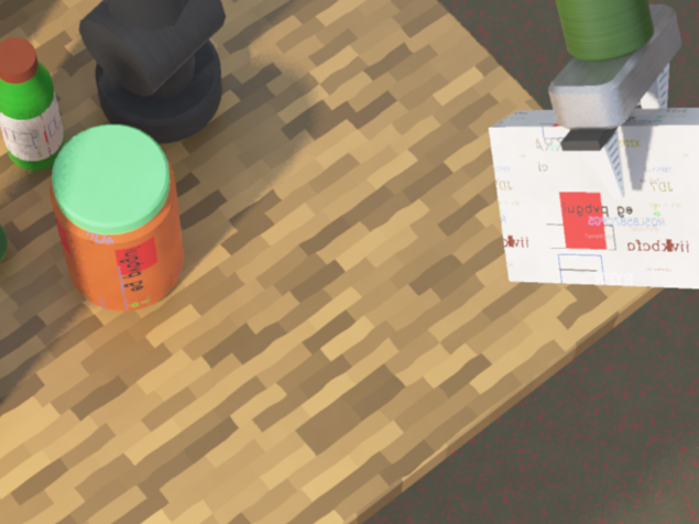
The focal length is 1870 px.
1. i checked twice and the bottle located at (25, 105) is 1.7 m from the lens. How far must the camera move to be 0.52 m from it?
1.18 m
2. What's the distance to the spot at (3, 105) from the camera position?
about 1.703 m
